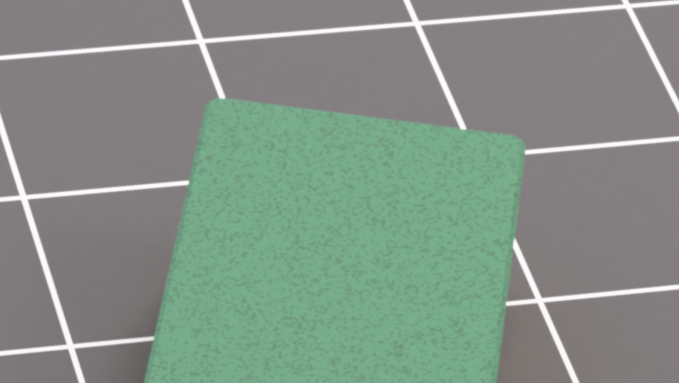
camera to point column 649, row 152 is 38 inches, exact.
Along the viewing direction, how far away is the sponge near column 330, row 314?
around 34 inches
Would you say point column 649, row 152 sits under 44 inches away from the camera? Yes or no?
yes
